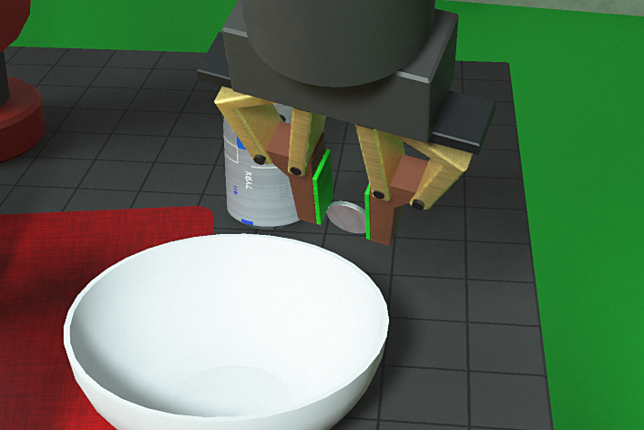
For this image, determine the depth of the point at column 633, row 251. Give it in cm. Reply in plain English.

Estimated at 253 centimeters.

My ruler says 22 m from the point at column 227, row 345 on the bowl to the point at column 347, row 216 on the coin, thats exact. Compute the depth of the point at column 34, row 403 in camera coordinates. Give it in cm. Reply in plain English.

About 62 centimeters from the camera.

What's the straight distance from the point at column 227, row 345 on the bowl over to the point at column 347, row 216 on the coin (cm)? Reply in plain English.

22 m can't be right. It looks like about 22.5 centimeters.

